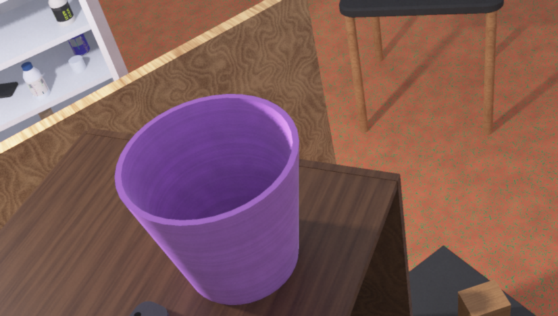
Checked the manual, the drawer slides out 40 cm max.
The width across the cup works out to 8 cm.
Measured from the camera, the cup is 37 cm away.
